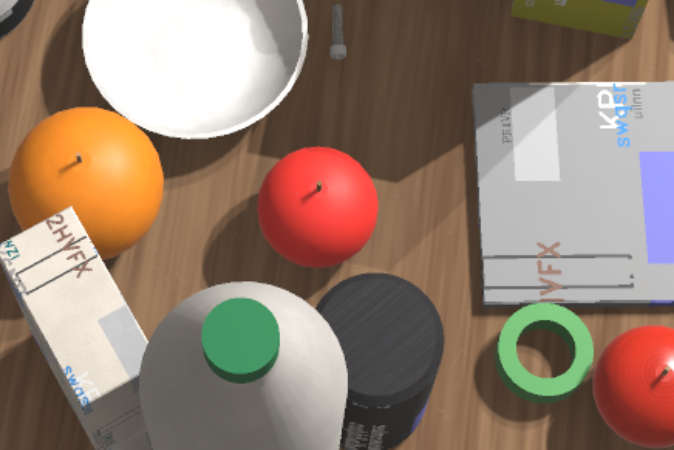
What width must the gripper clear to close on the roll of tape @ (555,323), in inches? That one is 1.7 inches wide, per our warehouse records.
1.7
